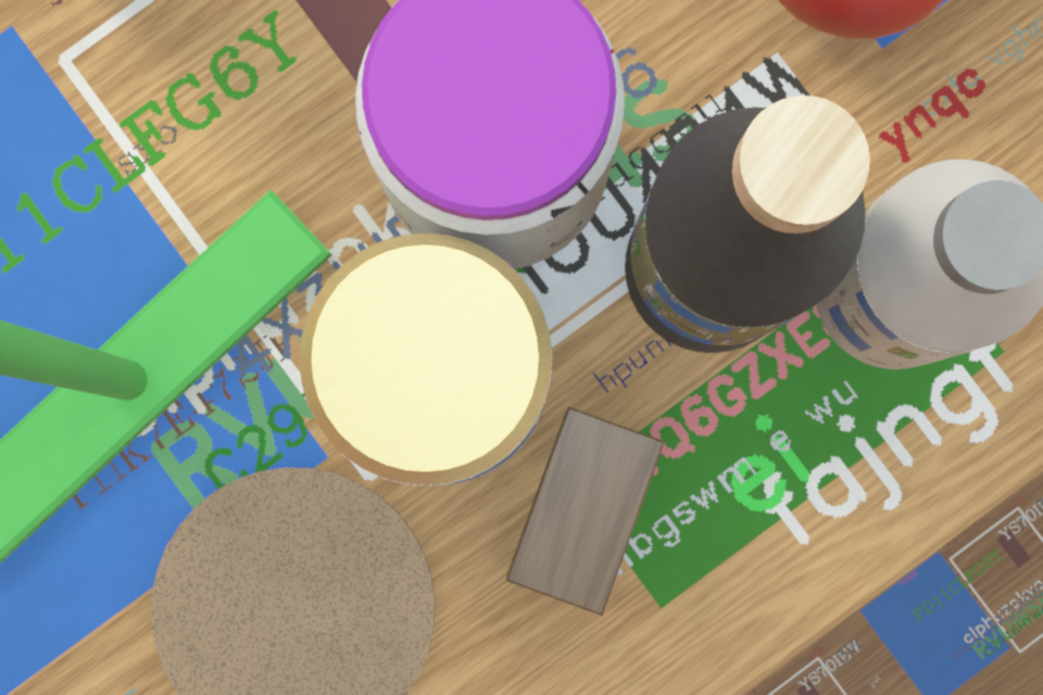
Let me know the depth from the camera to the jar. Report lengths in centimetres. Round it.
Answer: Depth: 56 centimeters.
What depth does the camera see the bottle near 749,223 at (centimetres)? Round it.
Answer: It's 49 centimeters away.
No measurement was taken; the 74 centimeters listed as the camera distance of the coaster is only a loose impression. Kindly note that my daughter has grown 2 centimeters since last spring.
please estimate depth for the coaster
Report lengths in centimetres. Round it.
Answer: Its depth is about 68 centimeters.
